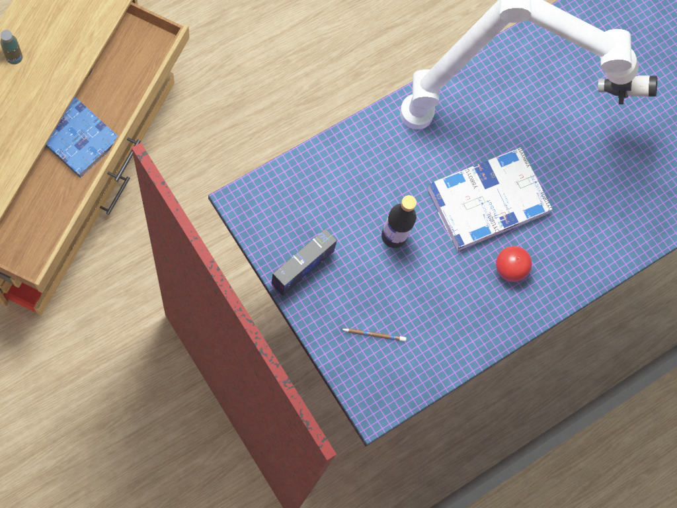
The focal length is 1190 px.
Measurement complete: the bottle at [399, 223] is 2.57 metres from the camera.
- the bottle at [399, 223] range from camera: 2.57 metres
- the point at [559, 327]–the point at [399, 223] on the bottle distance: 1.19 metres
